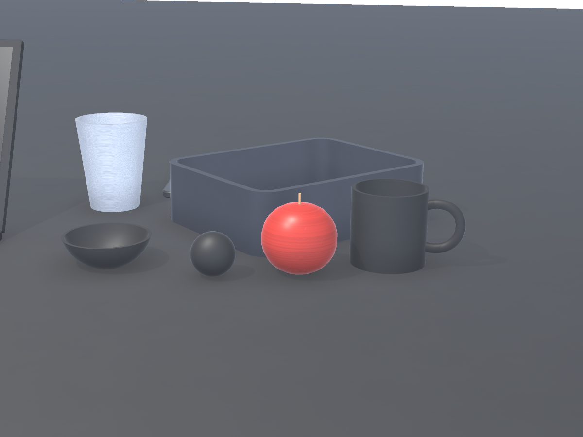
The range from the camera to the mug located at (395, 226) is 34 inches.
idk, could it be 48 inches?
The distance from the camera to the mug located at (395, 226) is 34 inches.
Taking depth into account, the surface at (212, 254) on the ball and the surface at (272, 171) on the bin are 12.1 inches apart.
